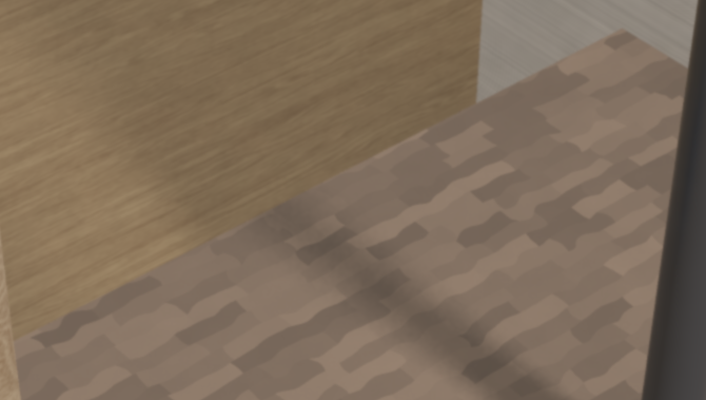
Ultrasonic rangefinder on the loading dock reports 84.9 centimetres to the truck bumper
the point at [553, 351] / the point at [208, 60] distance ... 179 centimetres
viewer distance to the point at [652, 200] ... 89.5 centimetres
